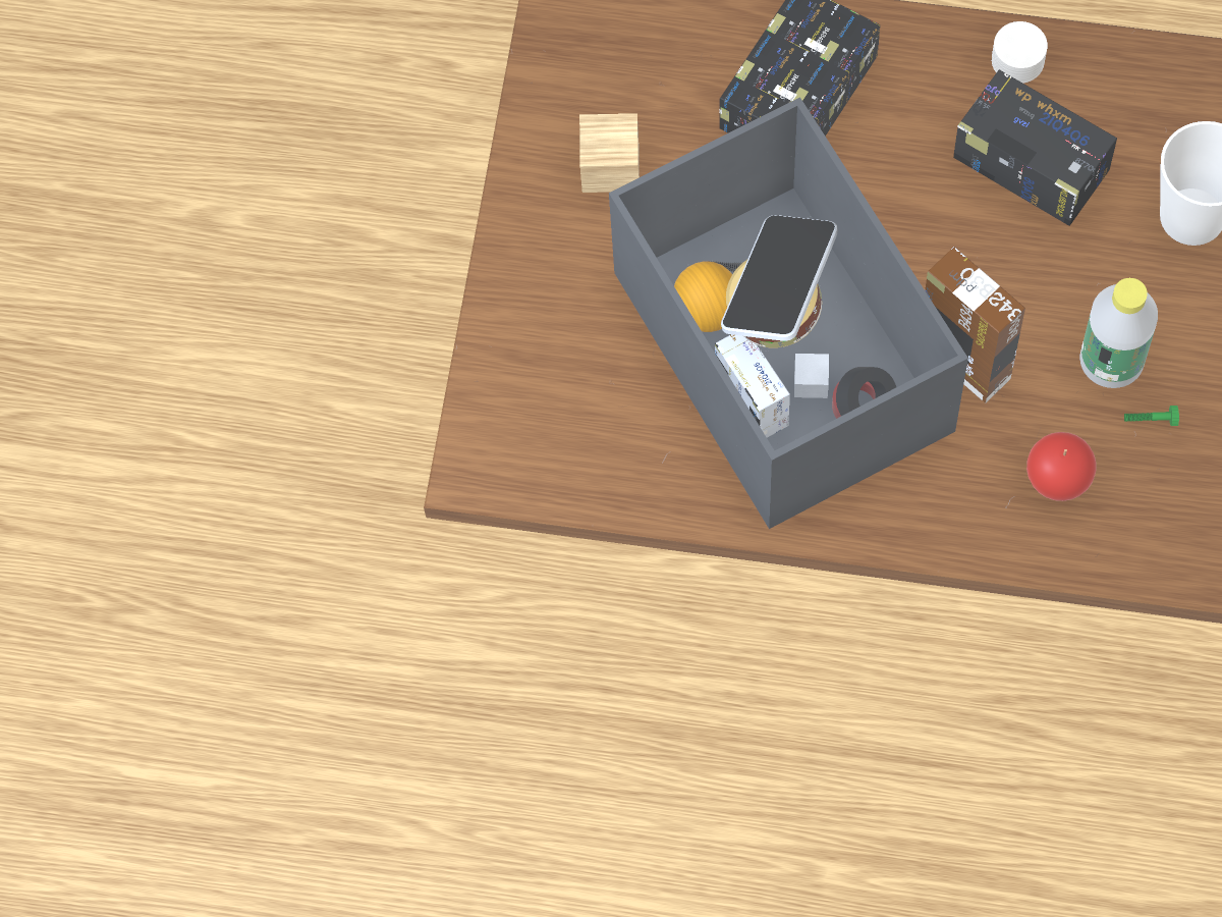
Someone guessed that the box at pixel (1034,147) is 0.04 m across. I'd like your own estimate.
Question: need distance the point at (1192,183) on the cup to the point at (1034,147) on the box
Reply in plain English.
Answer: From the point at (1192,183) on the cup to the point at (1034,147) on the box it is 0.17 m.

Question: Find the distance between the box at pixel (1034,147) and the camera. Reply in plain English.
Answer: Measured from the camera, the box at pixel (1034,147) is 3.05 m away.

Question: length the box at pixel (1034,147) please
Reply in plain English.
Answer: Along its longest axis, the box at pixel (1034,147) measures 0.14 m.

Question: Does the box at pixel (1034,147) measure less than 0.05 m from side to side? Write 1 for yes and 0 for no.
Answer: 0

